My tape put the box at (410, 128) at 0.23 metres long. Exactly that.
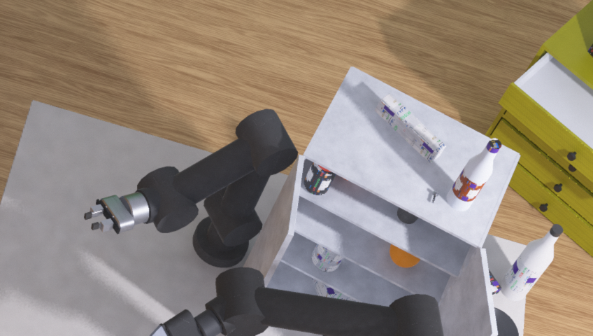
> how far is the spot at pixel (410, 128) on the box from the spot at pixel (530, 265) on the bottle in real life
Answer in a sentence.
I get 0.77 metres.
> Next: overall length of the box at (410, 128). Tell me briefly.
0.23 metres end to end.
